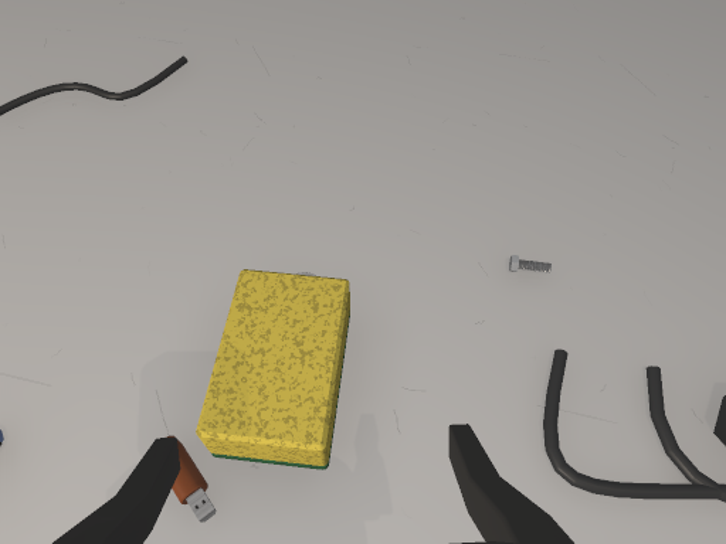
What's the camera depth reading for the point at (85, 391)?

29.5 cm.

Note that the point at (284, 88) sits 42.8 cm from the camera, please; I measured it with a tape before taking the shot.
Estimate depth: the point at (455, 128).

40.6 cm.

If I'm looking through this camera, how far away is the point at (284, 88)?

42.8 cm.

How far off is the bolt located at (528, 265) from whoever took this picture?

33.2 cm.

